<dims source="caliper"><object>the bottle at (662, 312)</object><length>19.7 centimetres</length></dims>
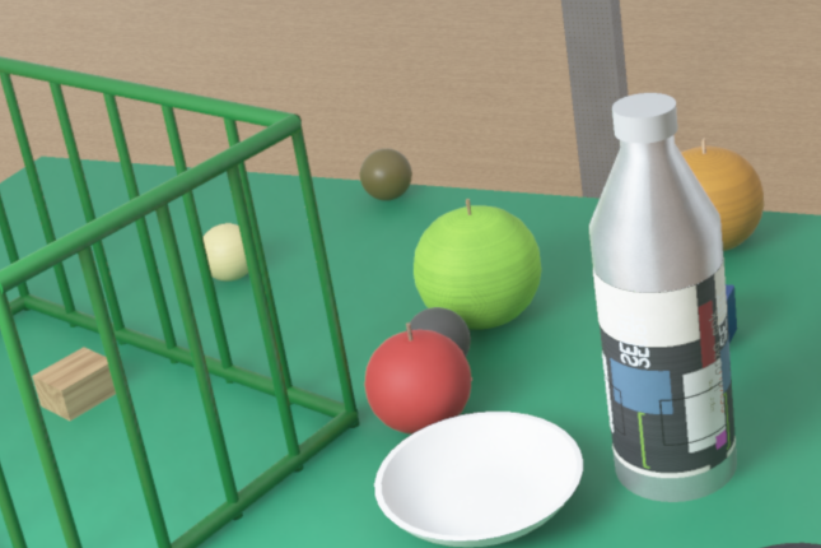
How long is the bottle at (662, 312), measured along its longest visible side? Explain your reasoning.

Actual span = 19.7 cm (given)
There's nothing to calculate: the length is 19.7 cm.
